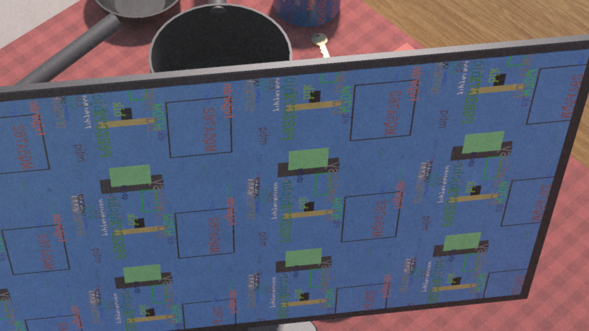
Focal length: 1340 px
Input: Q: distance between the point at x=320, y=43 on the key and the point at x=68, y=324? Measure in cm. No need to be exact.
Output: ~61 cm
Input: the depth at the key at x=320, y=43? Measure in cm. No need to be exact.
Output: ~172 cm
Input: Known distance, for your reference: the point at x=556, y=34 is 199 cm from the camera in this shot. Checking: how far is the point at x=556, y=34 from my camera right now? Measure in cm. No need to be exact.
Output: 199 cm
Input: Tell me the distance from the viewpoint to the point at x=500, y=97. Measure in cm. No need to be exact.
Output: ~107 cm
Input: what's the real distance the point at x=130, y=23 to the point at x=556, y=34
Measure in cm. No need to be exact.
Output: ~65 cm
